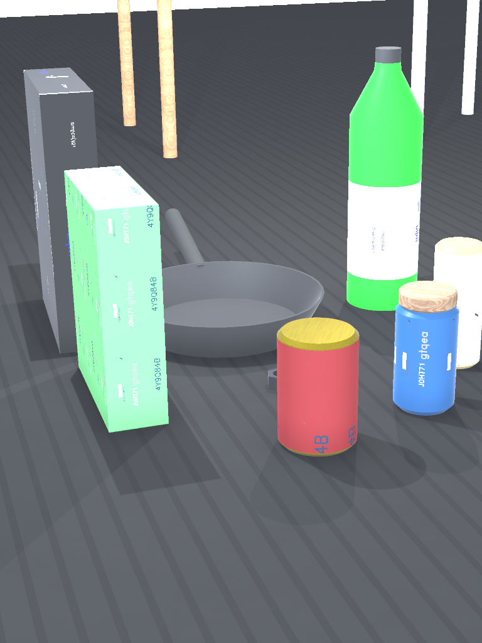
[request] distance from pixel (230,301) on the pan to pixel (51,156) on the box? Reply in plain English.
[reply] Close to 32.6 cm.
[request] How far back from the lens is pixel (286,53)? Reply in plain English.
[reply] Close to 379.4 cm.
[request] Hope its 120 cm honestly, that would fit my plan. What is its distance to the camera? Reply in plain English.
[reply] Maybe 379.4 cm.
